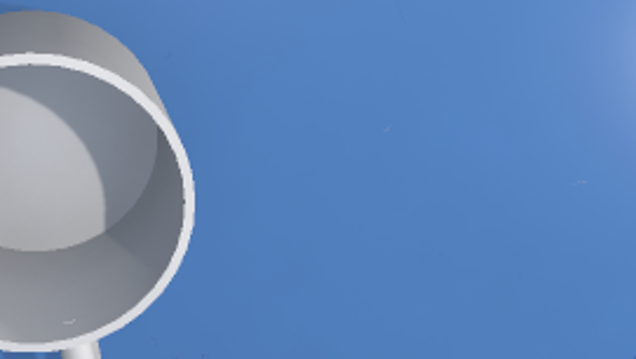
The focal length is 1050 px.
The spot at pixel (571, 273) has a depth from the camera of 45 centimeters.
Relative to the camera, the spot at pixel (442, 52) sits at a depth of 41 centimeters.
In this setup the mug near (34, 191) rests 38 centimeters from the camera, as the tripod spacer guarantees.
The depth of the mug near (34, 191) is 38 centimeters.
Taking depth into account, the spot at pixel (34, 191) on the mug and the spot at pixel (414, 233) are 15 centimeters apart.
